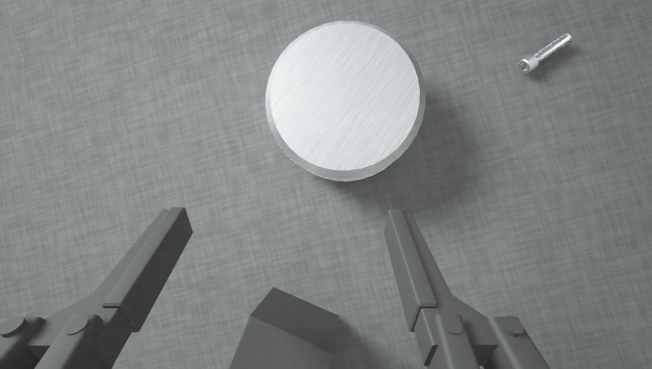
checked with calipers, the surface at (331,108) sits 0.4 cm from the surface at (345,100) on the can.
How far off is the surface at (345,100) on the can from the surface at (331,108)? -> 0.4 cm
